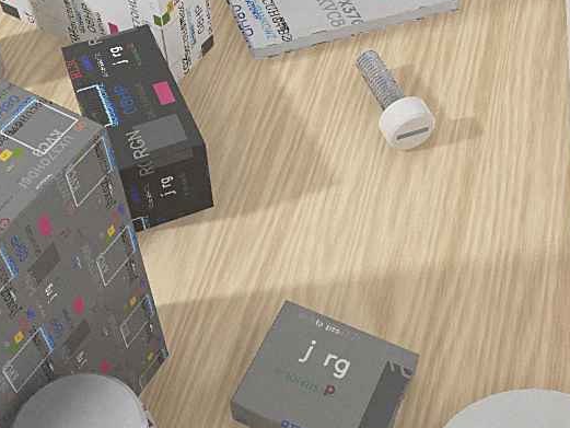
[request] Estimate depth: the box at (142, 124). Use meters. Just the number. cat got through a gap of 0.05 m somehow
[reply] 0.544
